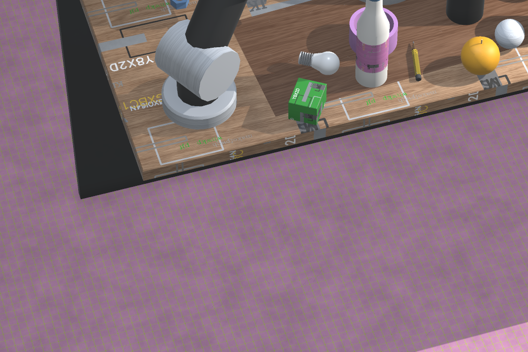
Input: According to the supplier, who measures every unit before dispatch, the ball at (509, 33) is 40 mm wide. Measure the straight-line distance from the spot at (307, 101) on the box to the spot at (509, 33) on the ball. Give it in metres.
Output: roughly 0.3 meters
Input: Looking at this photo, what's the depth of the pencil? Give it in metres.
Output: roughly 2.95 meters
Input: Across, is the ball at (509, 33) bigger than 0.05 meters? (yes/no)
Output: no
